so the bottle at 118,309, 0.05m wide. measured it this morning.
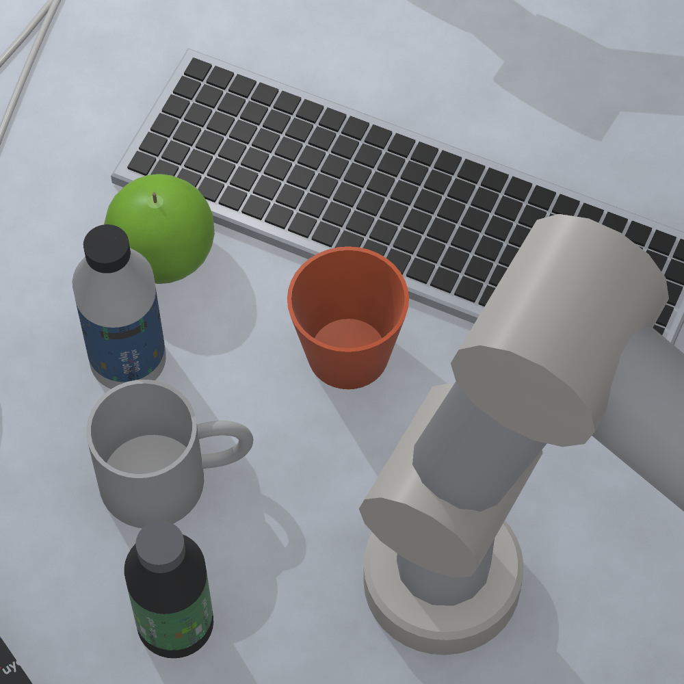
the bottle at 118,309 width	0.05m
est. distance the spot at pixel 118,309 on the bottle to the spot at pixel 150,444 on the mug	0.11m
